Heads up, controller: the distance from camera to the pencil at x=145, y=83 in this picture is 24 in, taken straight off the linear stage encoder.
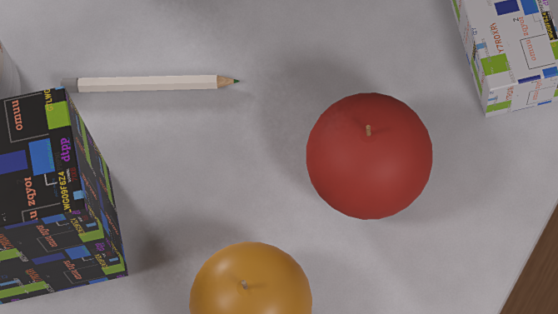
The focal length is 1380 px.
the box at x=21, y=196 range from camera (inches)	20
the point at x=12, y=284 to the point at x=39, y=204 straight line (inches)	3
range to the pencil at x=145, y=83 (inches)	24
